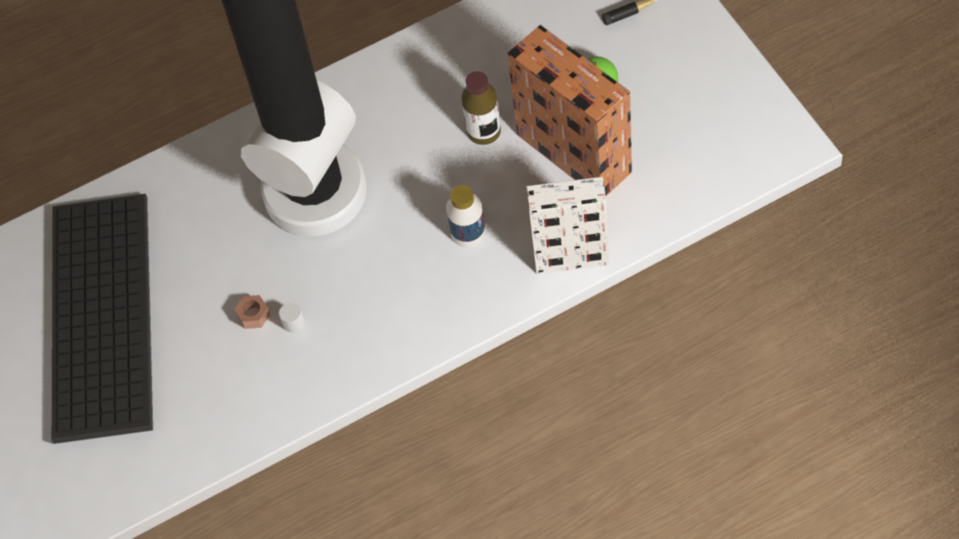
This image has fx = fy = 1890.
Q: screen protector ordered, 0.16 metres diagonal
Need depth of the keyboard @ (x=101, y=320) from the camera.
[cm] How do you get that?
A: Actual size ~ 13.1 cm
Opposite edges: (52, 319), (150, 317)
Size in the image = sqrt((150 - 52)**2 + (319 - 317)**2) = 98 px
Distance = focal length * actual size / size in the image = 1890 * 13.1 / 98 = 252.6 cm
